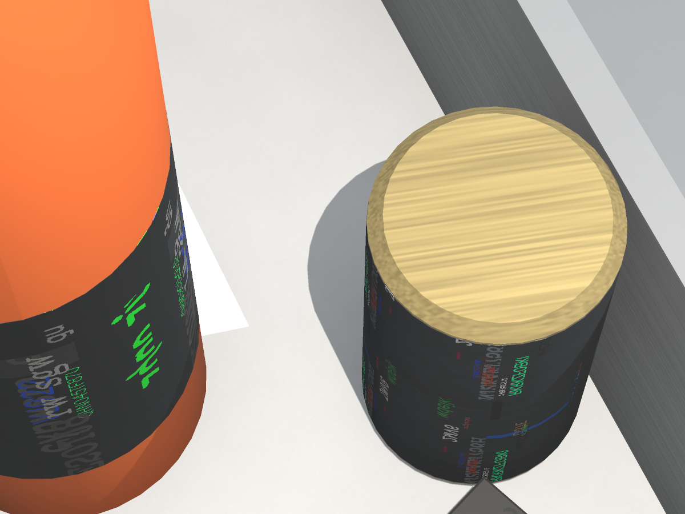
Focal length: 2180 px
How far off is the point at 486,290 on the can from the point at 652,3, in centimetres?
20.3cm
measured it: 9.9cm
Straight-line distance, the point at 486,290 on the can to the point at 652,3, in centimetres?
9.9cm
